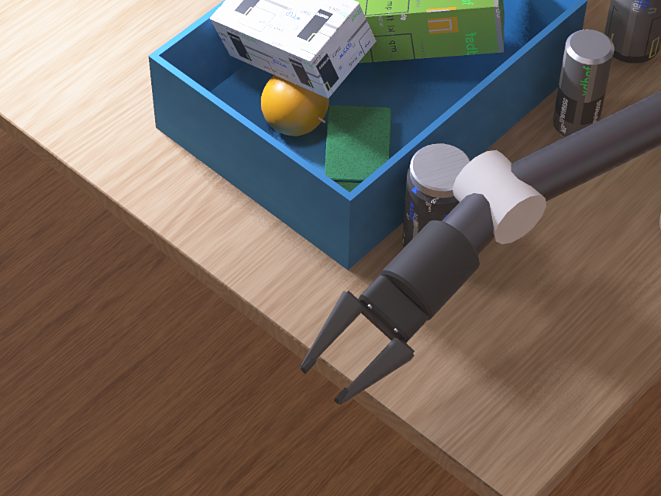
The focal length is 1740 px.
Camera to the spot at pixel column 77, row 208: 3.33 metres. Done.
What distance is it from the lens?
3.33 metres
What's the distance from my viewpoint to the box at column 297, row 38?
roughly 2.14 metres
